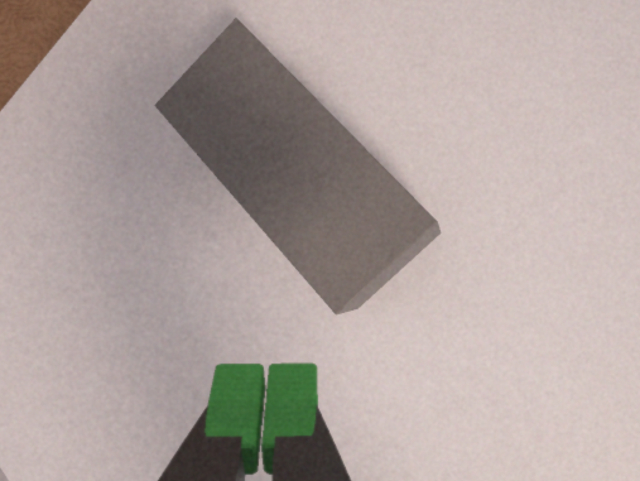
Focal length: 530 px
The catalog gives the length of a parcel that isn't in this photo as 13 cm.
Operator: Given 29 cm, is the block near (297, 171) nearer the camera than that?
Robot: yes
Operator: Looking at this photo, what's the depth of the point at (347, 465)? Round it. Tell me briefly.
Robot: Roughly 27 cm.
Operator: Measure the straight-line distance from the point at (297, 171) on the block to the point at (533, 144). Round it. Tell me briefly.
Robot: 12 cm
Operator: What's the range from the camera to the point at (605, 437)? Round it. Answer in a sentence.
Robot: It's about 25 cm away.
